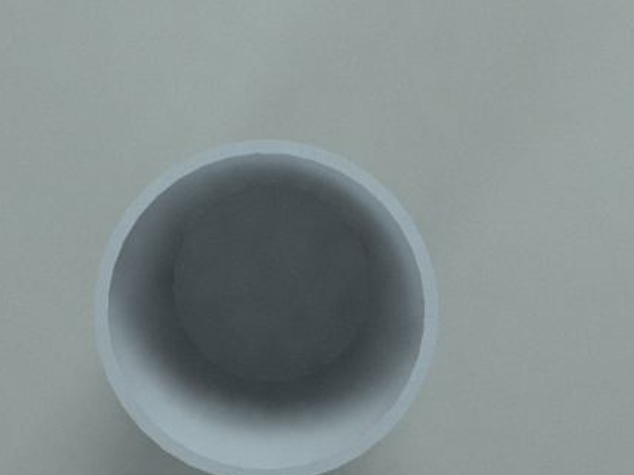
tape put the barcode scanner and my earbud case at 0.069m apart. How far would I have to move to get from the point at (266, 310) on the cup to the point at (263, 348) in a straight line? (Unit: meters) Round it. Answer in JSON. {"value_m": 0.01}
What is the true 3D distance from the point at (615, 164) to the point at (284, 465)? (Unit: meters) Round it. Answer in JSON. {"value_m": 0.13}
